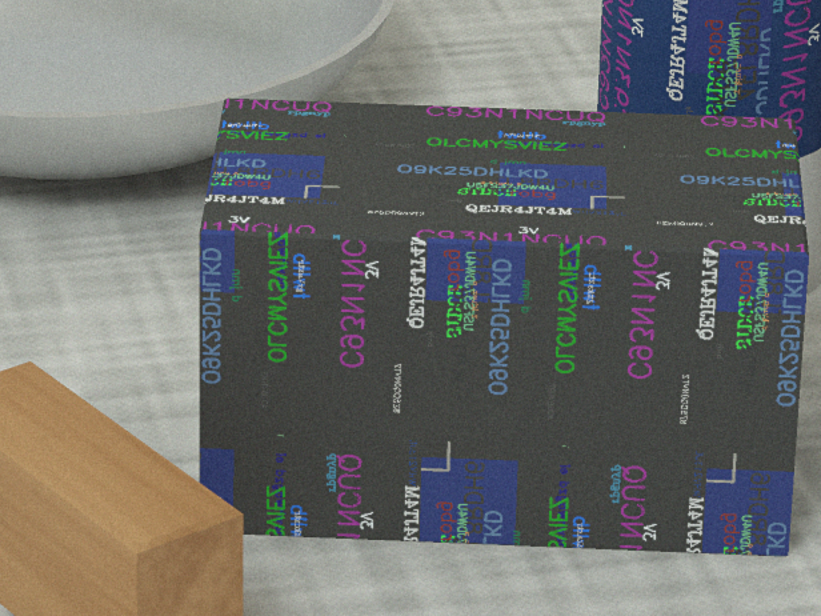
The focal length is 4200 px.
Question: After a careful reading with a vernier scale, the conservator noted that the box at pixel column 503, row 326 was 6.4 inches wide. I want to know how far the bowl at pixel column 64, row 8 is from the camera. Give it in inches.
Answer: 57.6 inches.

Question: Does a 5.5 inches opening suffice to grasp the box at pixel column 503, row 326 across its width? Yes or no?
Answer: No.

